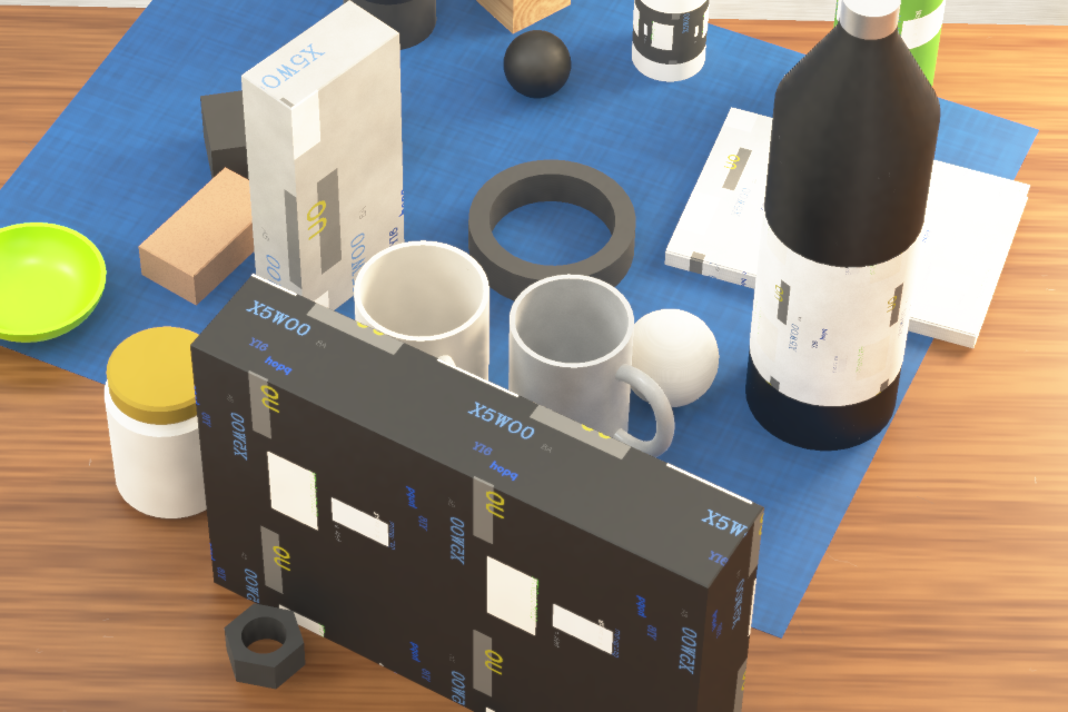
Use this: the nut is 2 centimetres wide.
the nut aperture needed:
2 centimetres
